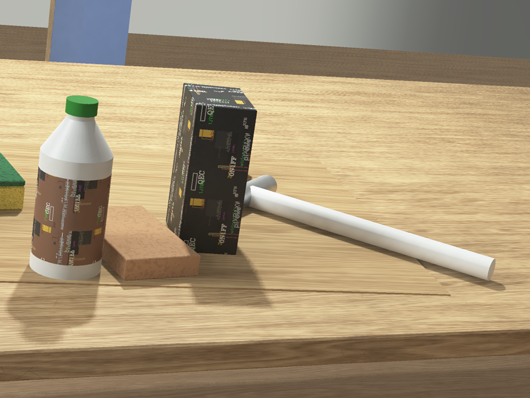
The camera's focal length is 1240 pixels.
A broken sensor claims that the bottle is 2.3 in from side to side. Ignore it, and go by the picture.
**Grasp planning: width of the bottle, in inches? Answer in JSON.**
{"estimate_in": 2.7}

